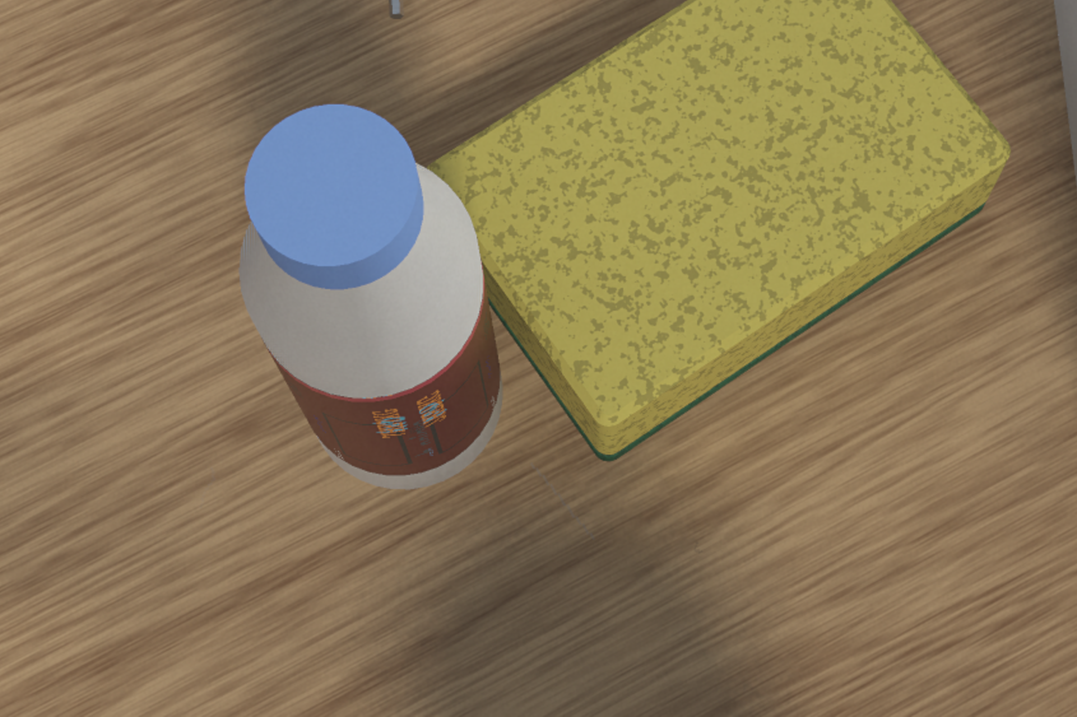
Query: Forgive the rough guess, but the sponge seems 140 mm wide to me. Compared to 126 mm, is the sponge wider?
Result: No.
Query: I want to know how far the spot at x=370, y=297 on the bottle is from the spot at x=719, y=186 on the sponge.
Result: ~120 mm.
